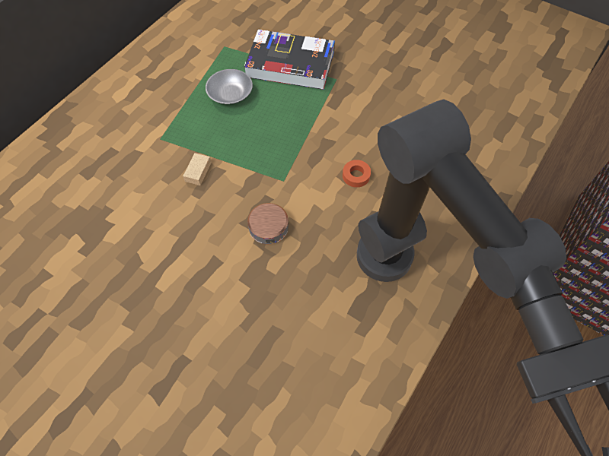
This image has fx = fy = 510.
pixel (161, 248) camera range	42.1 in
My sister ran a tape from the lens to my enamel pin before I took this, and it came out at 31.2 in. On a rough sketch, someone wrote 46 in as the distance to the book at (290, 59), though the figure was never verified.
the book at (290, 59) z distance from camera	50.6 in
